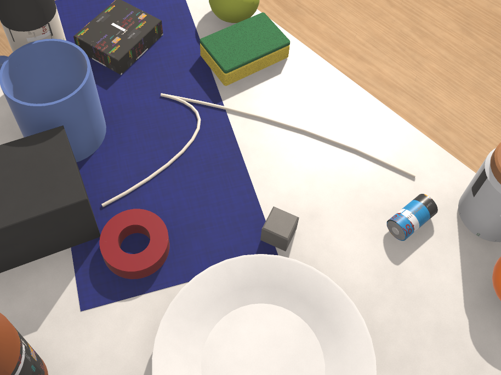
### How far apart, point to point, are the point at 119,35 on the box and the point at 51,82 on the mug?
11.1 cm

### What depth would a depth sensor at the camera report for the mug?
69.2 cm

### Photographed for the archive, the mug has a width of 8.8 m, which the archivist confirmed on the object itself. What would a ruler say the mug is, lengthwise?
13.7 cm

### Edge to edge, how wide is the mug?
That 8.8 m doesn't fit this picture. I'd estimate 8.8 cm.

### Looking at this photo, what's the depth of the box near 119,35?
75.7 cm

